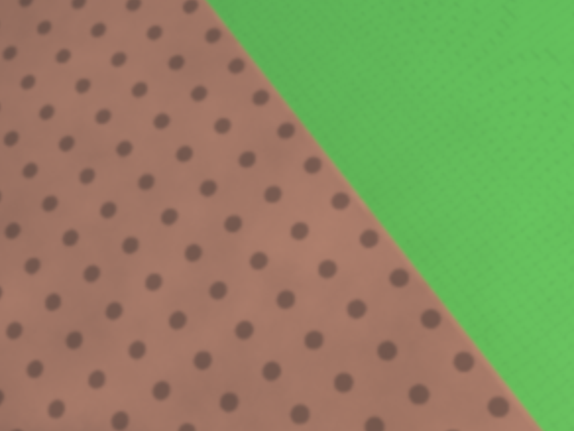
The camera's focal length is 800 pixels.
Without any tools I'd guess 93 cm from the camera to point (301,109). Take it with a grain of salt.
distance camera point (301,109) 118.3 cm.
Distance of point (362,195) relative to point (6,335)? 84 cm.
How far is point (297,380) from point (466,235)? 82.2 cm.
